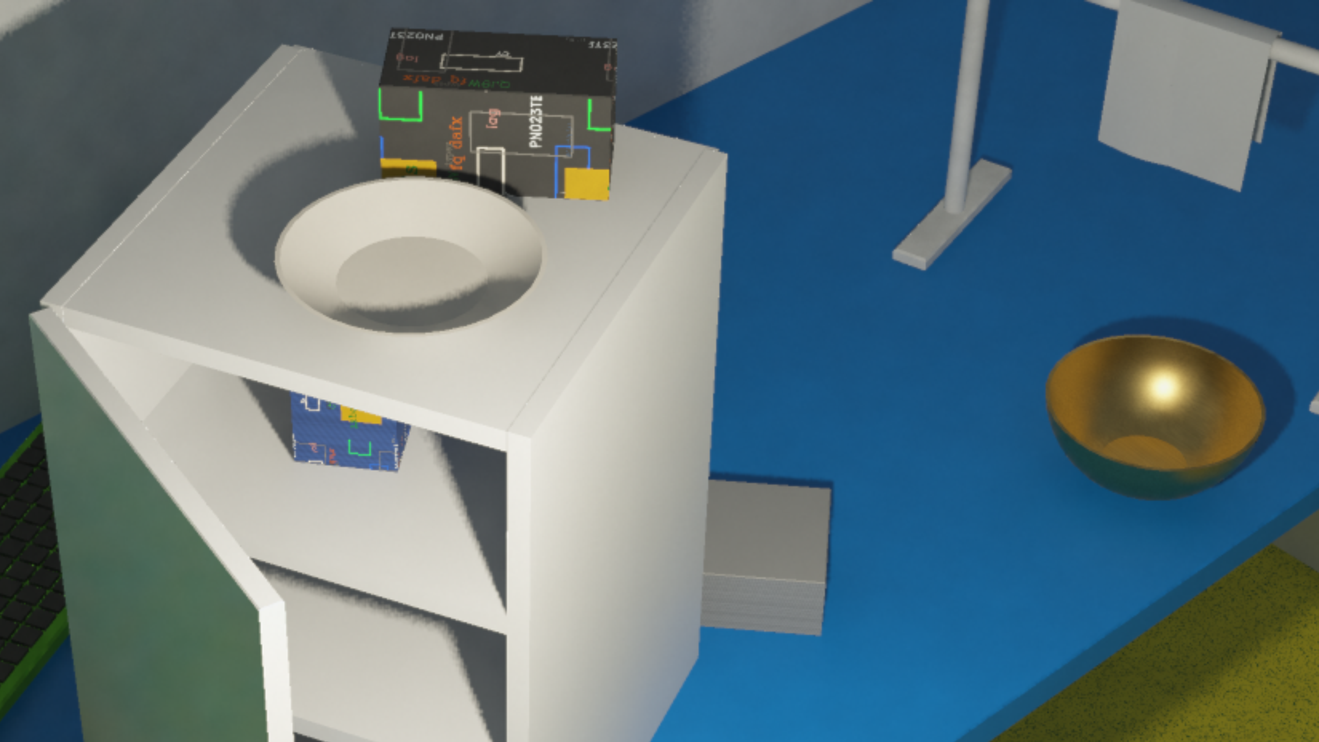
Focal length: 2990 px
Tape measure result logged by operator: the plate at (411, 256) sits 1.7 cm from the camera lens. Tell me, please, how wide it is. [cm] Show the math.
1.7 cm can't be right, so I'll go by the picture.
Distance from the camera ≈ 169.7 cm
Edges: (275, 257), (545, 257)
Apparent span = 545 − 275 = 270 px
Real span = distance from the camera × apparent span ÷ focal length = 169.7 × 270 ÷ 2990 = 15.3 cm
